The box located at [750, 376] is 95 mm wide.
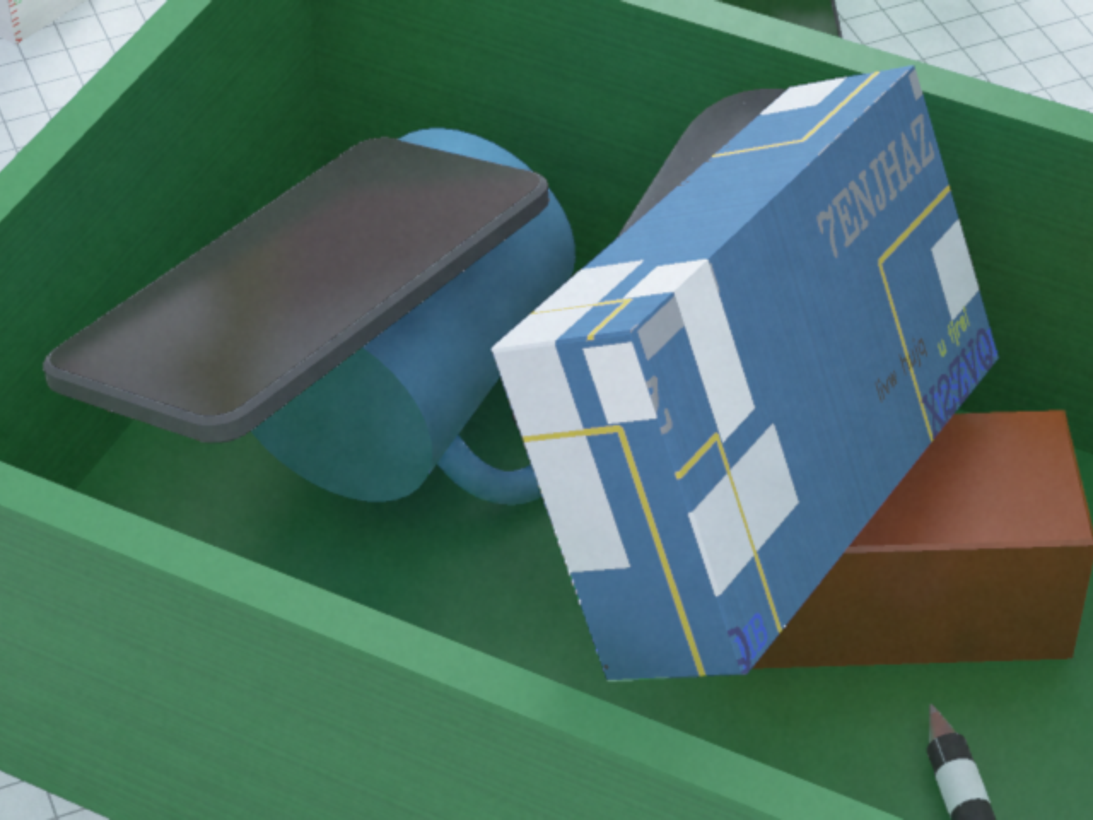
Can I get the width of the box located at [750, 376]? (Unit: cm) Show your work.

Physical size = 9.5 cm (as stated)
There's nothing to calculate: the width is 9.5 cm.
